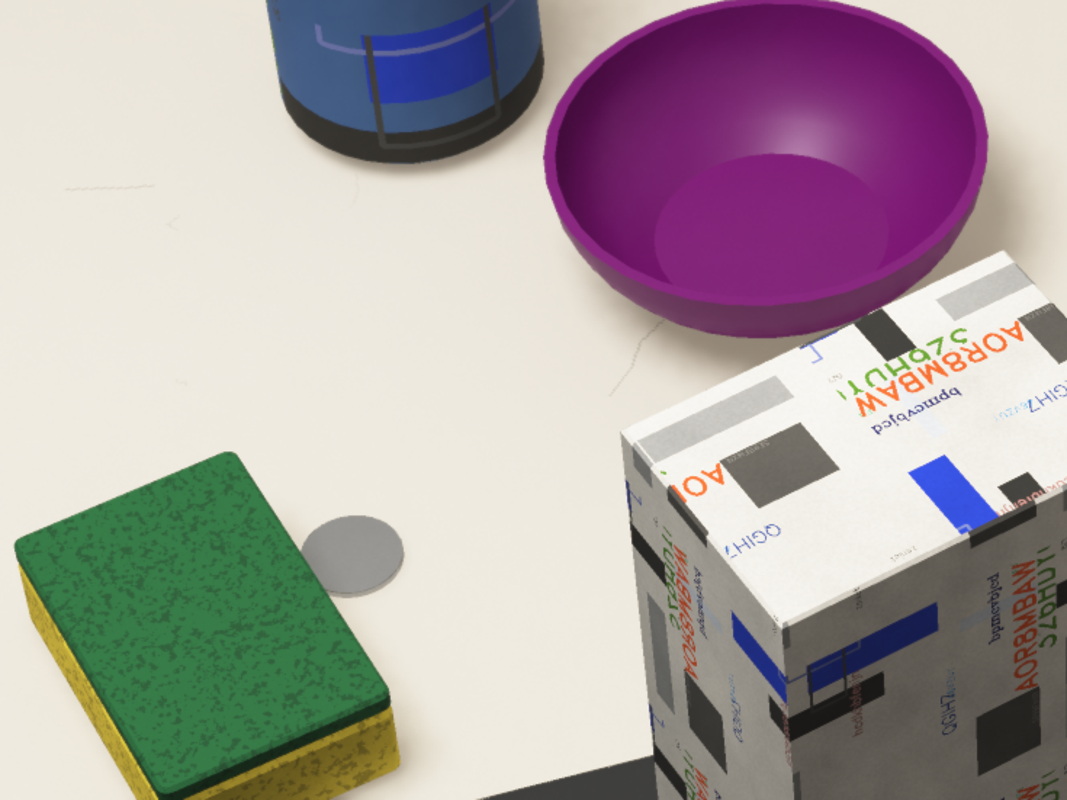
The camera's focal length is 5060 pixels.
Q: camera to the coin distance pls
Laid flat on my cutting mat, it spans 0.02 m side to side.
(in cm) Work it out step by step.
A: Actual size ≈ 2.0 cm (from the question)
Opposite edges: (319, 577), (394, 528)
Apparent size = √((394 − 319)² + (577 − 528)²) = 90 px
Distance from the camera = focal length × actual size / apparent size = 5060 × 2.0 / 90 = 112.4 cm
